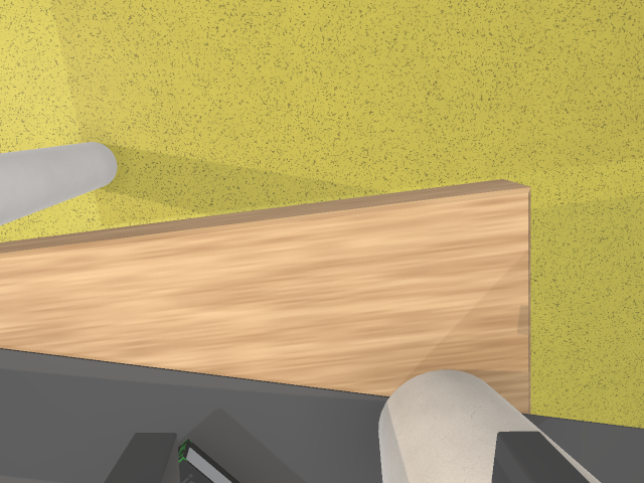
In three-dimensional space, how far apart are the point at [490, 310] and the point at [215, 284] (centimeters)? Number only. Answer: 11
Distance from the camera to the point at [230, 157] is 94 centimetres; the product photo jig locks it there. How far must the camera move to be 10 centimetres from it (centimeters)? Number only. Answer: 84
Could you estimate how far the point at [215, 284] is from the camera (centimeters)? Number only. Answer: 20
